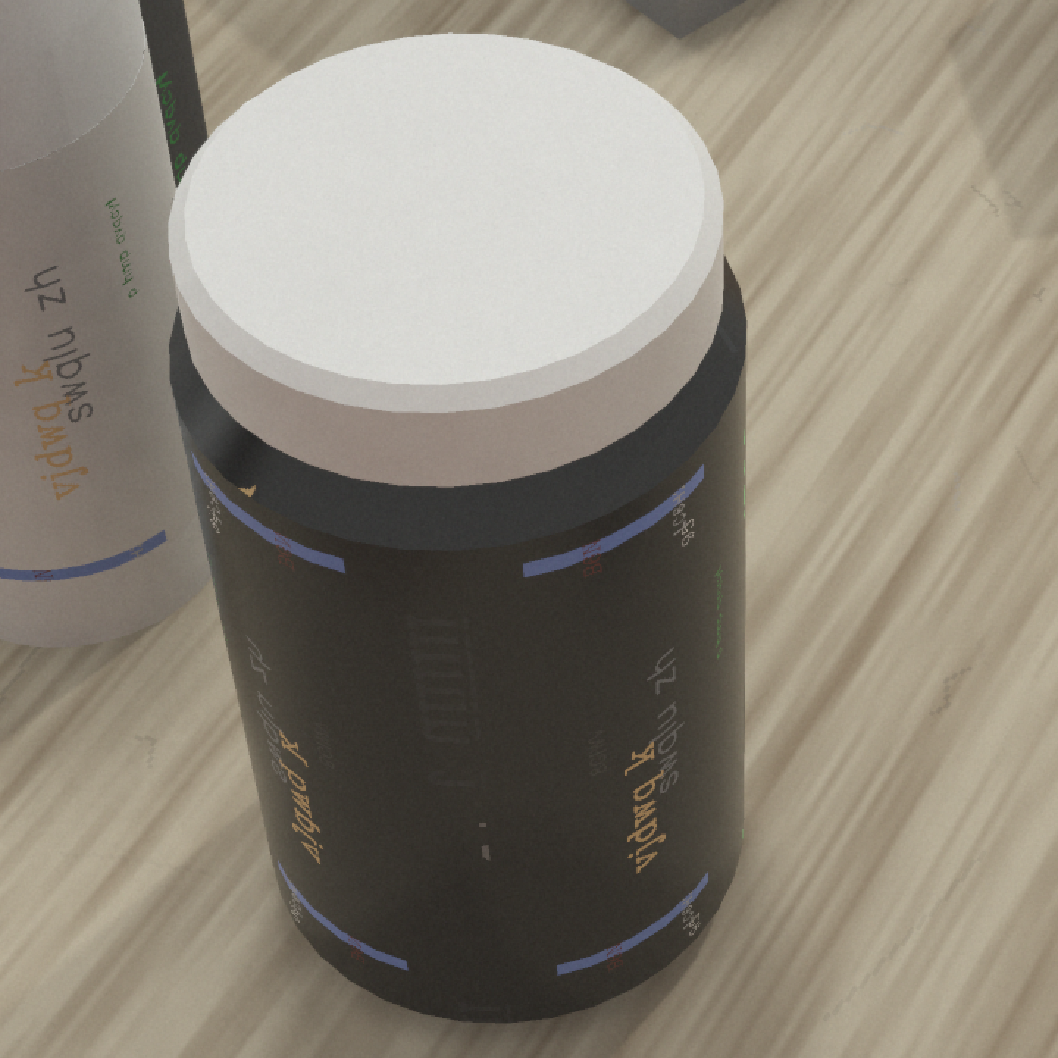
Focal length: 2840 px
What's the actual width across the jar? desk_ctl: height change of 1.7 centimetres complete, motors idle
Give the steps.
Depth ≈ 32.3 cm
Edges: (202, 528), (745, 528)
Size in pixels = 745 − 202 = 543 px
True size = depth × size in pixels ÷ focal length = 32.3 × 543 ÷ 2840 = 6.2 cm
